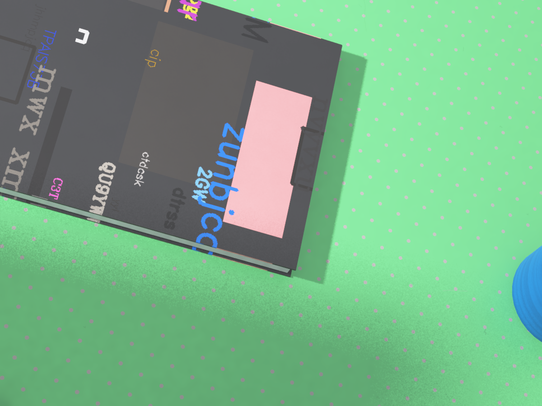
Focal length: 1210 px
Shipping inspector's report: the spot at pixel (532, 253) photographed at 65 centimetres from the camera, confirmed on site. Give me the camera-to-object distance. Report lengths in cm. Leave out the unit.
65
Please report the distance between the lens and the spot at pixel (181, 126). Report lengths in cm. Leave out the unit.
62.9
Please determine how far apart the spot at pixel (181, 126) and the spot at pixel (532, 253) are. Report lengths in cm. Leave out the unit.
19.9
